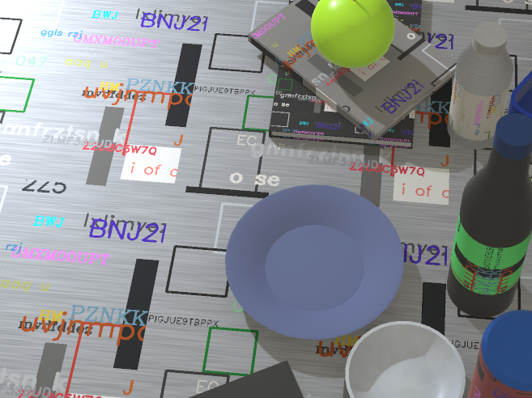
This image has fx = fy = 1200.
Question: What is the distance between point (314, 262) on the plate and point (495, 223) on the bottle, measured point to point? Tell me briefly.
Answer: Somewhere around 20.4 centimetres.

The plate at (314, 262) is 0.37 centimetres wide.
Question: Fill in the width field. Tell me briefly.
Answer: Roughly 15.6 centimetres. The 0.37 centimetres figure must have the wrong number or unit.

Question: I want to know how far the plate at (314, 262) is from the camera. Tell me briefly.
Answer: The camera is 106 centimetres from the plate at (314, 262).

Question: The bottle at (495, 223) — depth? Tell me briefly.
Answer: The depth is 92 centimetres.

